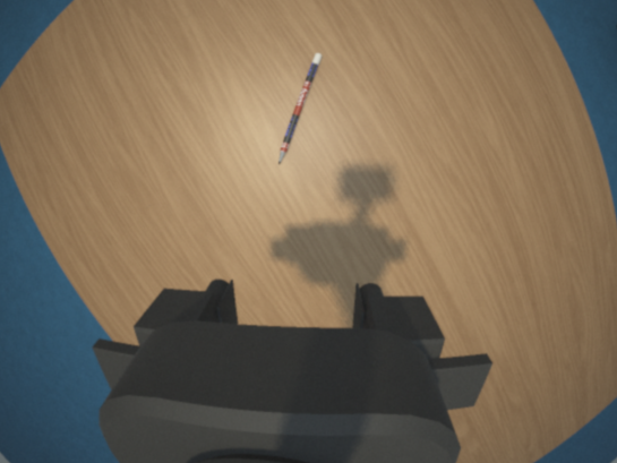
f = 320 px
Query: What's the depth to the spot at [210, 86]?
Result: Close to 32.1 cm.
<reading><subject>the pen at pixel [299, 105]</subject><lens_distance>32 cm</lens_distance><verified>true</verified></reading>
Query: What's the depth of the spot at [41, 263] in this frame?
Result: 127.5 cm.
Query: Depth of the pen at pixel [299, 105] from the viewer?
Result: You said it's 32 cm.
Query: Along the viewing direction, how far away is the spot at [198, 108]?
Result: 32.7 cm from the camera.
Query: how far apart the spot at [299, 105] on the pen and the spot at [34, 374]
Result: I get 238.7 cm.
